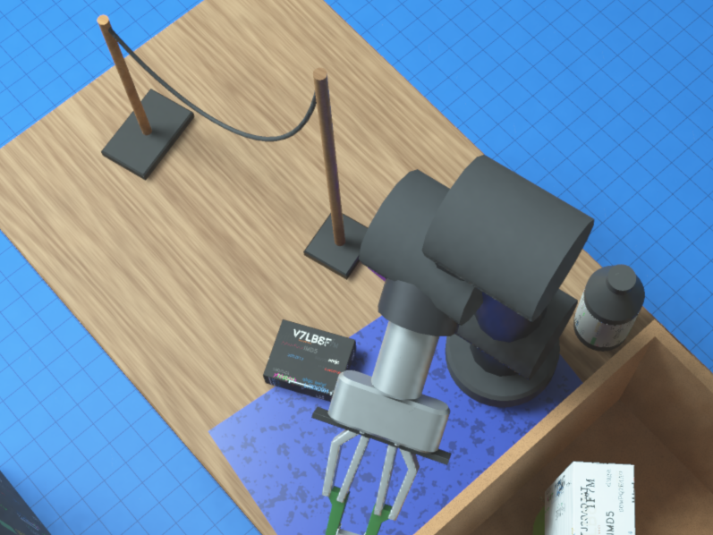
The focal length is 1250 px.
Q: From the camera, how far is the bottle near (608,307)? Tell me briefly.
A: Looks like 1325 mm.
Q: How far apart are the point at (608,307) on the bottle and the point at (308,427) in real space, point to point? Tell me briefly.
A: Around 361 mm.
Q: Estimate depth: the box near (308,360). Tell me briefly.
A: I'd say 1403 mm.
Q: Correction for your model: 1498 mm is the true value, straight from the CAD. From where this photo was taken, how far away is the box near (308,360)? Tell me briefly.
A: 1498 mm from the camera.
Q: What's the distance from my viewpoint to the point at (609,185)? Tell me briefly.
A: The depth is 2594 mm.
